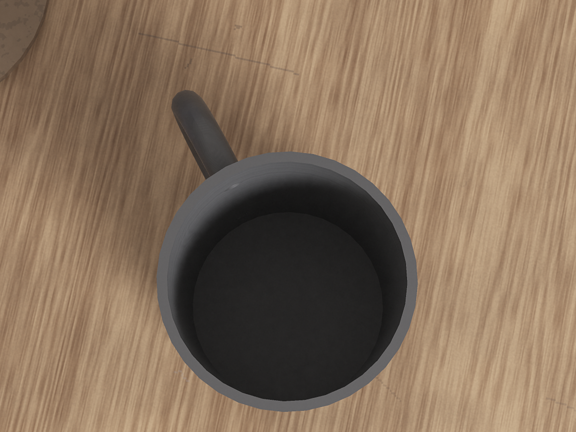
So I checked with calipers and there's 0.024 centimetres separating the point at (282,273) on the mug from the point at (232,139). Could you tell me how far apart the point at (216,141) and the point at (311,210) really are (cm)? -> about 8.5 centimetres
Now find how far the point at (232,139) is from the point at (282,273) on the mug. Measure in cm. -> That 0.024 centimetres doesn't fit this picture. I'd estimate 5.4 centimetres.
